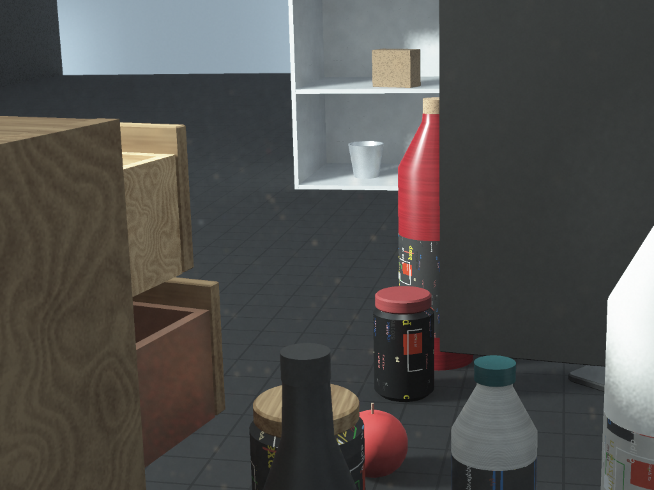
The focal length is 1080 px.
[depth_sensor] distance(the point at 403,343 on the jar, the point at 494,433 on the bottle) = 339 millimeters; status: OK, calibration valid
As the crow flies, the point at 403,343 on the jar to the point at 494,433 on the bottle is 339 millimeters.
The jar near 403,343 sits 1012 millimeters from the camera.
